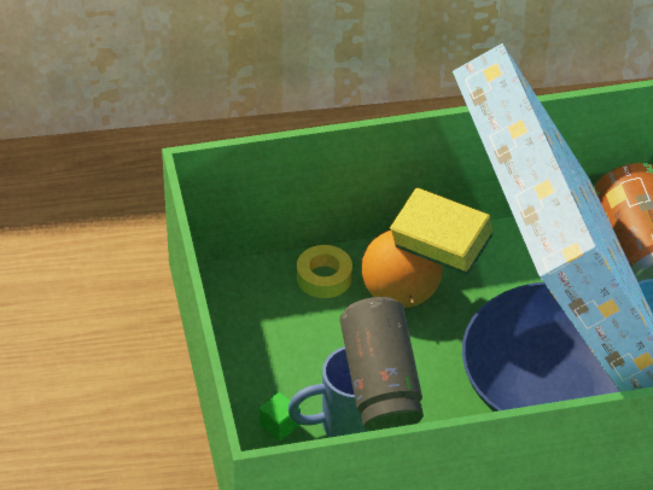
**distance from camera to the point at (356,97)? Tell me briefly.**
277 cm from the camera.

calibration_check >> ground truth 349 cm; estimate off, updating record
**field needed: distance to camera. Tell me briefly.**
According to the information above, 349 cm.

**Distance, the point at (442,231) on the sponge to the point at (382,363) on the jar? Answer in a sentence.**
It comes to 25 cm.

